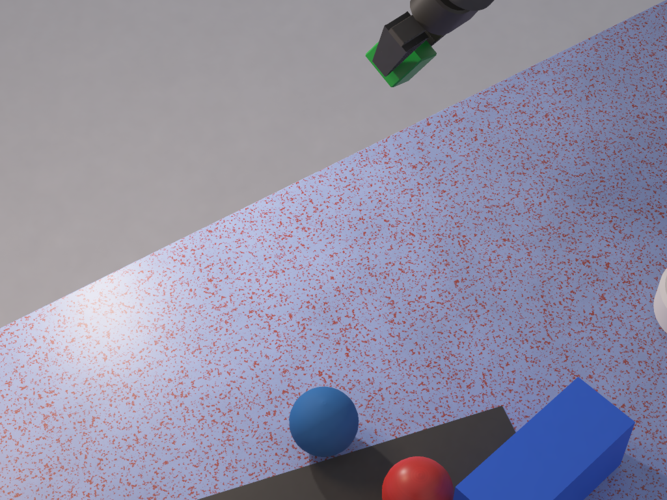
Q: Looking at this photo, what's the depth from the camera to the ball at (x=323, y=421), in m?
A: 1.112 m
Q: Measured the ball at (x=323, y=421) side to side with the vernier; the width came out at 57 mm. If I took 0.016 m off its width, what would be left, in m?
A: 0.041 m
